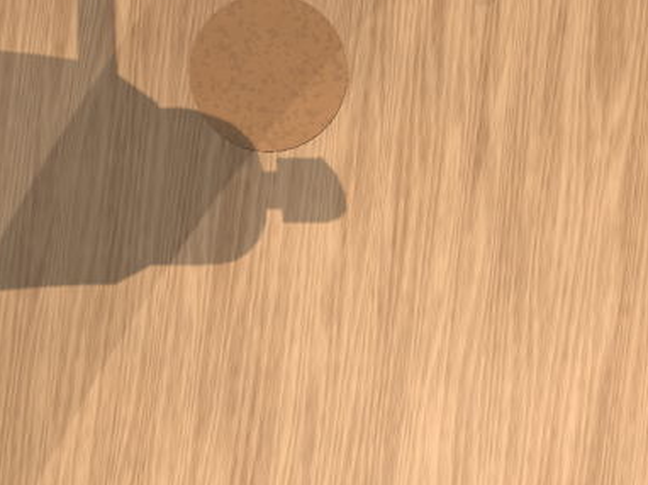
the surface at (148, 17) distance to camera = 0.396 m.
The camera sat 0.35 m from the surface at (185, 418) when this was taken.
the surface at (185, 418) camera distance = 0.35 m.
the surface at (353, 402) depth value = 0.344 m.
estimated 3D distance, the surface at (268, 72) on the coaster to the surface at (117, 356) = 0.182 m.
